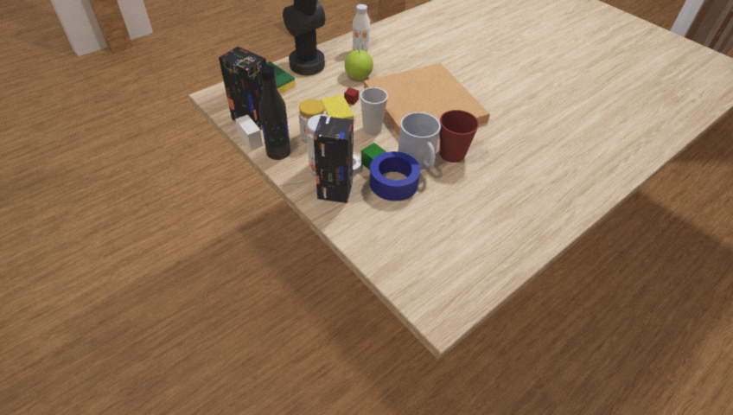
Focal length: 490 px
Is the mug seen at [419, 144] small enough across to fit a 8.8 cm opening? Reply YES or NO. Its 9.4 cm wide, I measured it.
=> NO.
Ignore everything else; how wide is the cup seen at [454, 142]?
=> 8.2 cm.
